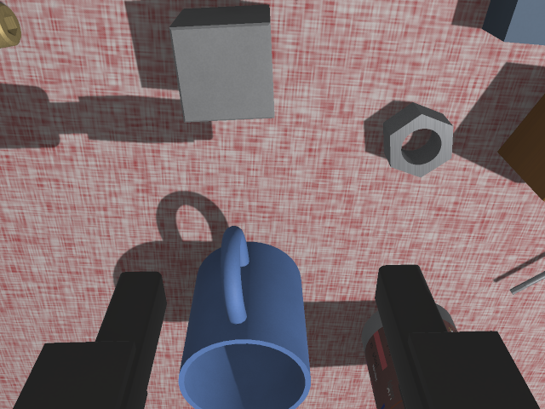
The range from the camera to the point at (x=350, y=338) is 34.8 cm.
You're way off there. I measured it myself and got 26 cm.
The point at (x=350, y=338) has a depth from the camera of 26 cm.
